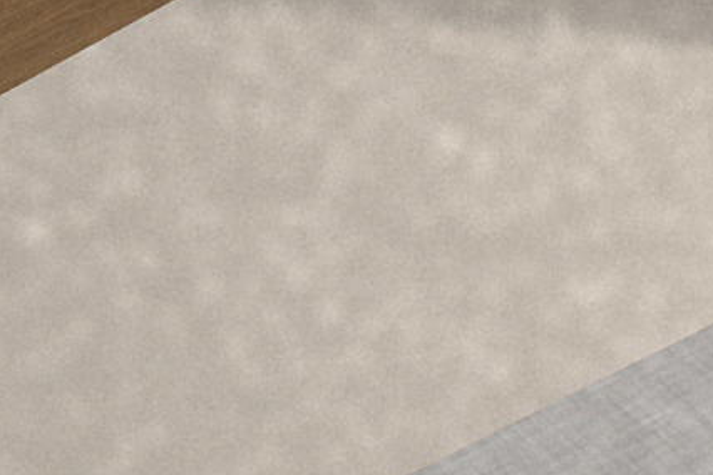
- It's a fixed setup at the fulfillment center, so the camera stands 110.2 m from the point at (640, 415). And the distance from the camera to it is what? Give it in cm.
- That 110.2 m doesn't fit this picture. I'd estimate 110.2 cm.
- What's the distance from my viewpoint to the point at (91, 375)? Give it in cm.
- 112.1 cm
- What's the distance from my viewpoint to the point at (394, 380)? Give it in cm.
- 111.7 cm
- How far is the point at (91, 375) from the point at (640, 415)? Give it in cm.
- 18.5 cm
